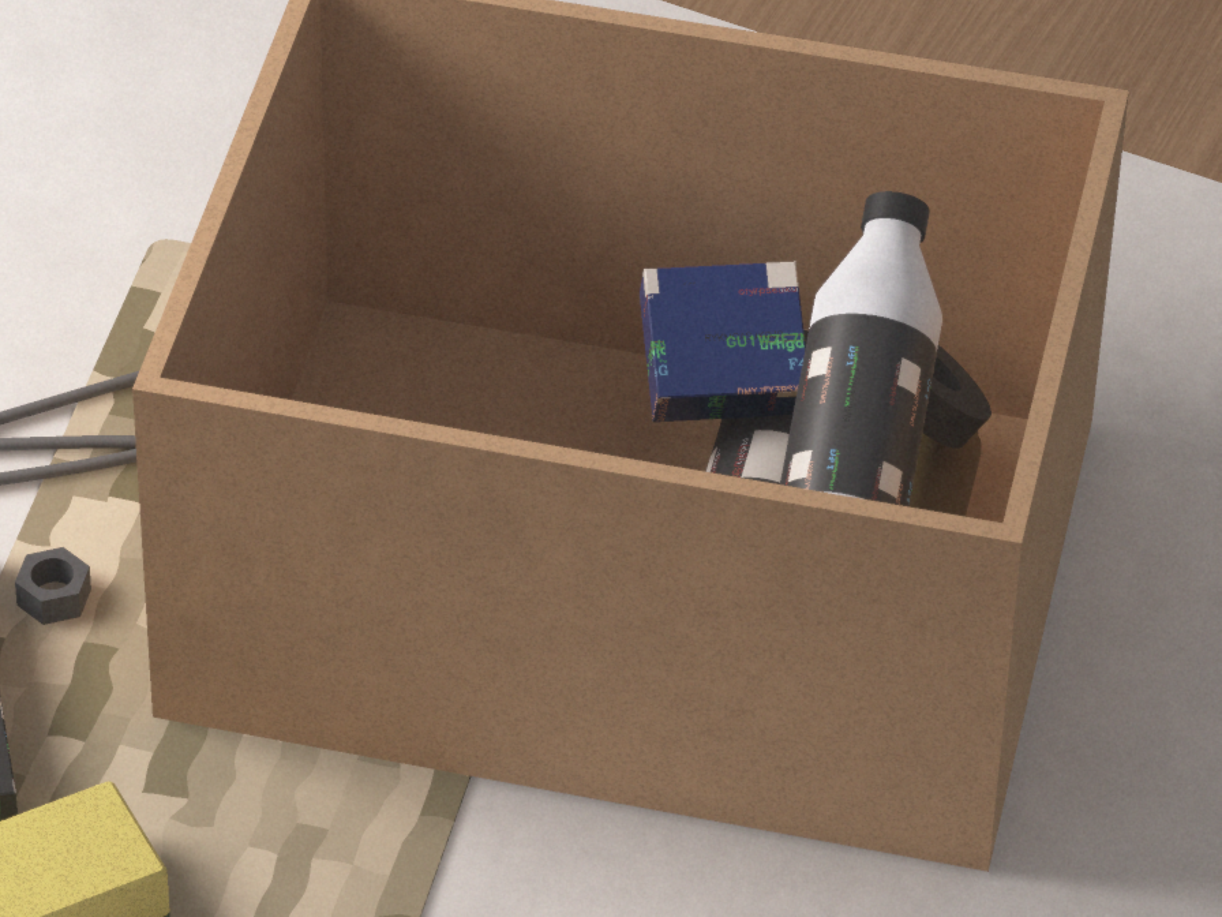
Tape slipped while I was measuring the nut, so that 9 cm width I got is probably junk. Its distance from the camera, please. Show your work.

True size ≈ 3.6 cm
Edge pixels: (15, 589), (90, 582)
Size in pixels = √((90 - 15)² + (589 - 582)²) = 75 px
Focal length ≈ 5550 px
Distance = focal length · true size / size in pixels = 5550 · 3.6 / 75 = 266.4 cm
